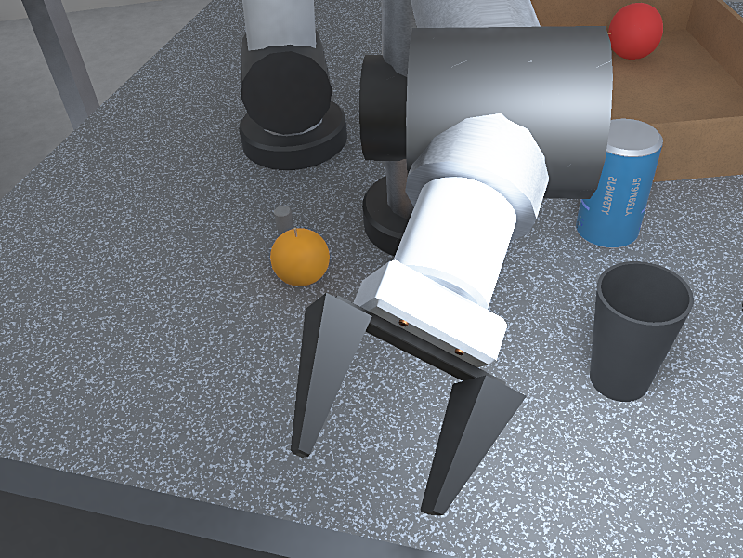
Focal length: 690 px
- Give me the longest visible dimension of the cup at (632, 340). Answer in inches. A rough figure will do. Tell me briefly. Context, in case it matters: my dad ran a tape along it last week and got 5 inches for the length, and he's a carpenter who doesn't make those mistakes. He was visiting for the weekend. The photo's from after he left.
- 5 inches end to end.
